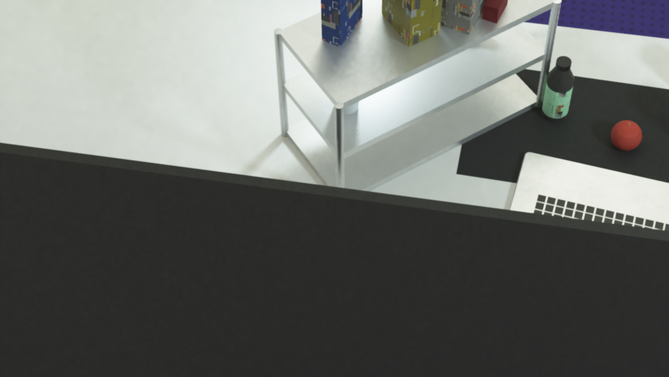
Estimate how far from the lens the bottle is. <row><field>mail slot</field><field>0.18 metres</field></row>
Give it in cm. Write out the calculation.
Physical size ≈ 5.2 cm
Edge pixels: (545, 87), (571, 91)
Apparent size = √((571 − 545)² + (91 − 87)²) = 26 px
Focal length ≈ 1330 px
Distance from the camera = focal length × physical size ÷ apparent size = 1330 × 5.2 ÷ 26 = 266.0 cm
